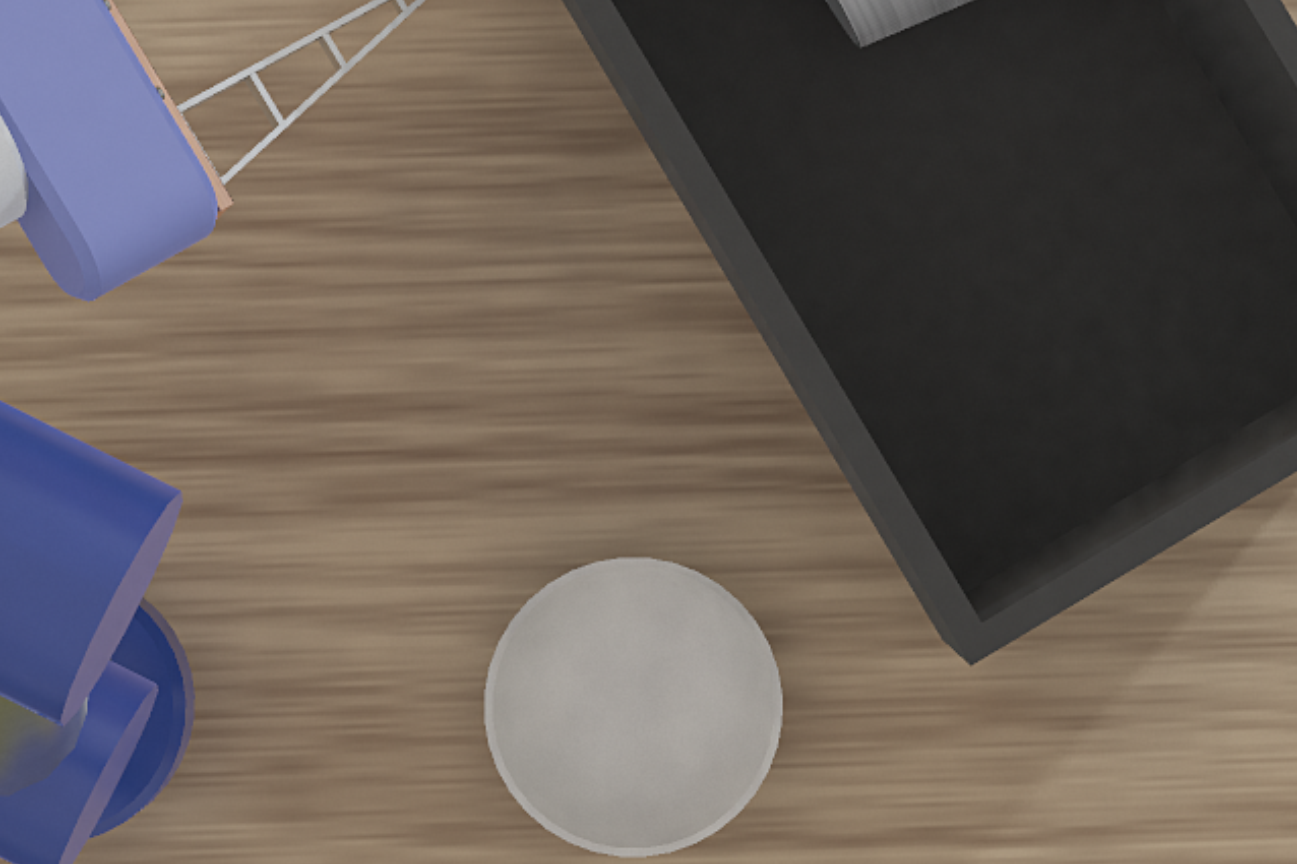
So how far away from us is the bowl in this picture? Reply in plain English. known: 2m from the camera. The bowl has a depth from the camera of 2m.
